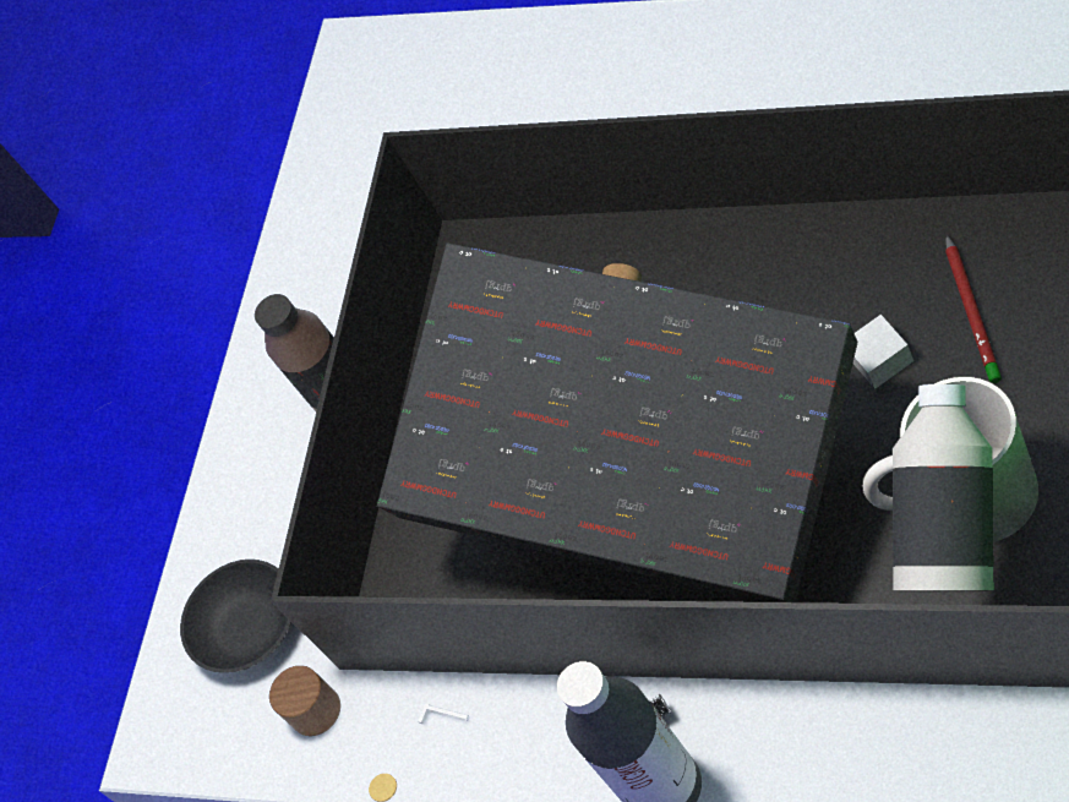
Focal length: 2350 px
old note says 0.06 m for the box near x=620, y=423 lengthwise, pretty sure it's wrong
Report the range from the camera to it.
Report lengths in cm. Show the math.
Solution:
True size ≈ 29.8 cm
Opposite edges: (412, 372), (826, 467)
Size in pixels = √((826 − 412)² + (467 − 372)²) = 425 px
Distance from the camera = focal length × true size ÷ size in pixels = 2350 × 29.8 ÷ 425 = 164.8 cm
